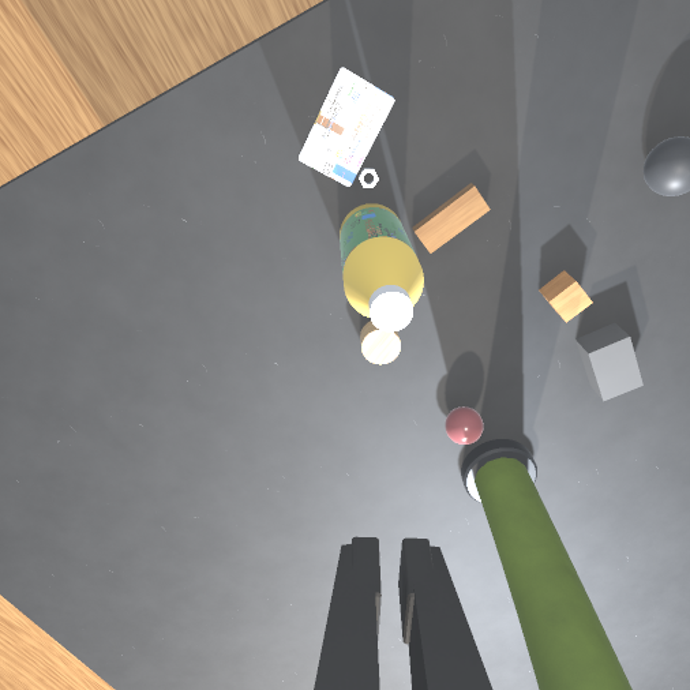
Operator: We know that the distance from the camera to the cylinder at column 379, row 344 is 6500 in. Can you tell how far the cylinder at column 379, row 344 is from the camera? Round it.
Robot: That 6500 in doesn't fit this picture. I'd estimate 23 in.
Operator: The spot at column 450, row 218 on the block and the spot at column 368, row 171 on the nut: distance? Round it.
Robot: I get 3 in.
